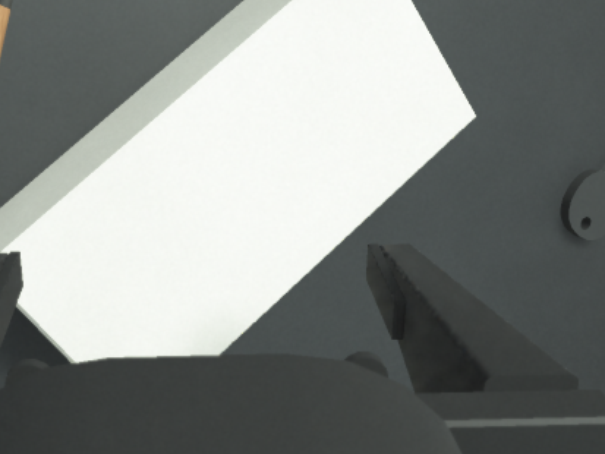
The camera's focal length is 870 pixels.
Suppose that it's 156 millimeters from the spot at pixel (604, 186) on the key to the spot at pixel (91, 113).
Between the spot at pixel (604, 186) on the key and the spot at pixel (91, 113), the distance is 156 millimeters.
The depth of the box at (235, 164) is 183 millimeters.
